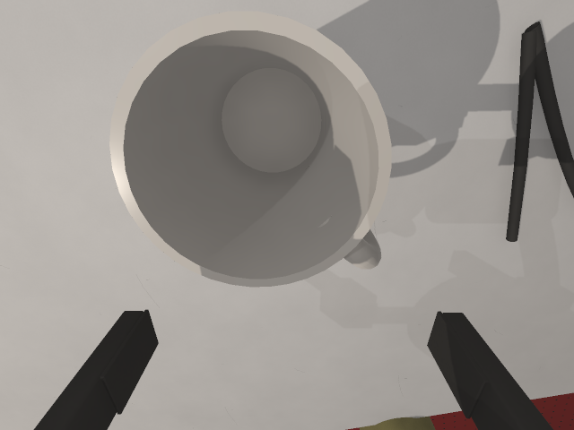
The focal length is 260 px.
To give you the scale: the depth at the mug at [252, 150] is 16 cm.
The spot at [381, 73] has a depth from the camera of 15 cm.
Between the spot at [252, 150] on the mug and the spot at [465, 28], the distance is 13 cm.
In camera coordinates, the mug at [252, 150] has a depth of 16 cm.
